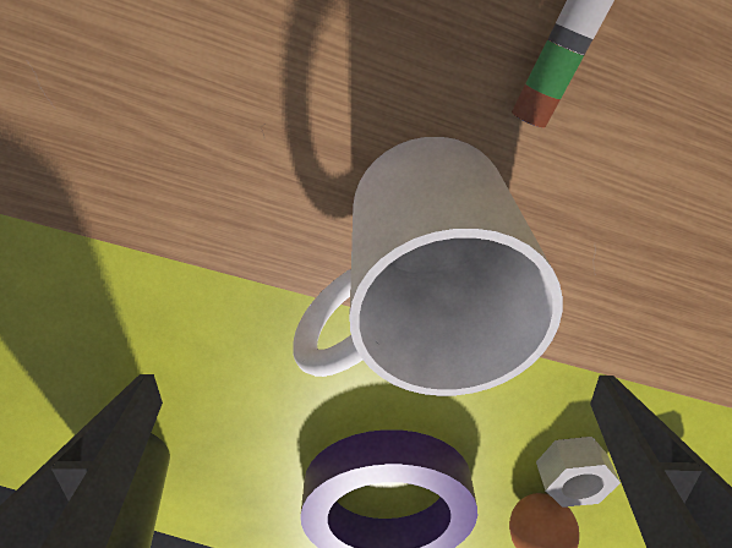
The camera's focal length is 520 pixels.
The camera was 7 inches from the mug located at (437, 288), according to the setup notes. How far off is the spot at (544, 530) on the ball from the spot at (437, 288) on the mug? 5.6 inches
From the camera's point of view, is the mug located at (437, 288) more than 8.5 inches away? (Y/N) N
